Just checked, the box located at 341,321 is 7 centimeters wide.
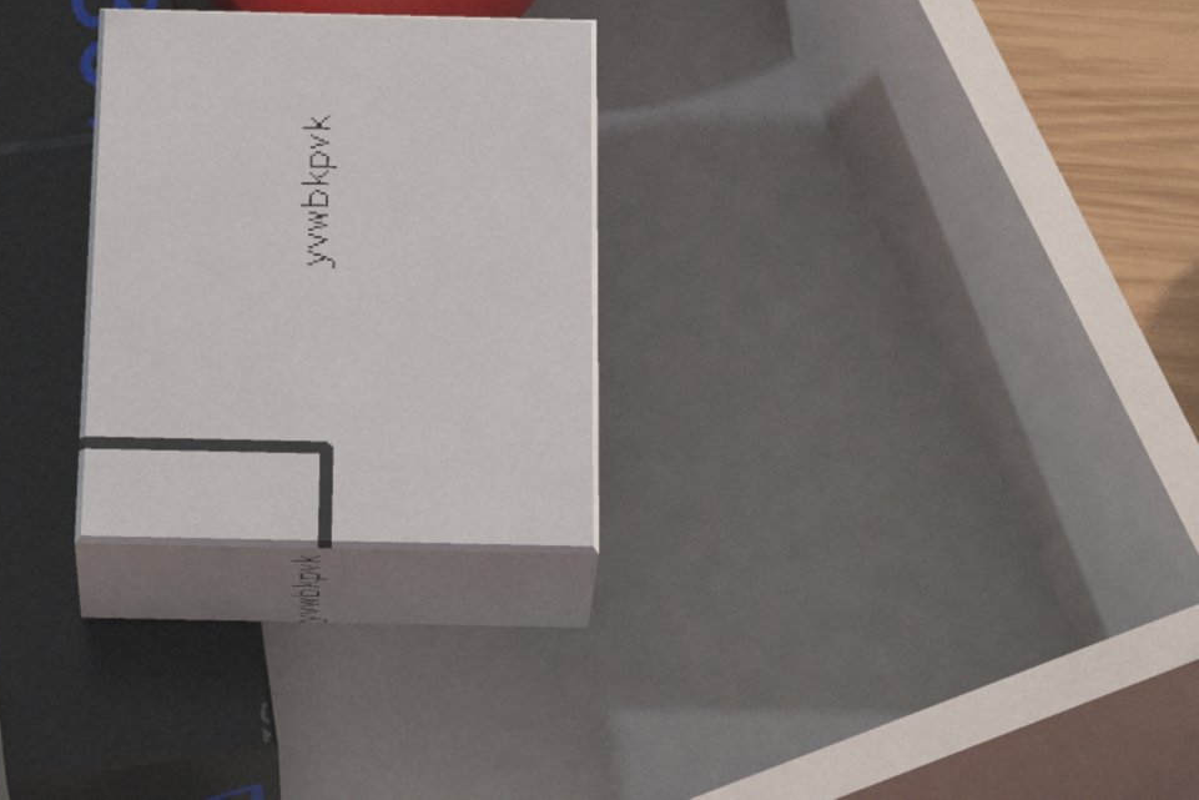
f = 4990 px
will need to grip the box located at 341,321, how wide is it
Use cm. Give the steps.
Actual span = 7.0 cm, as given
No estimate is needed, so the answer is 7.0 cm.
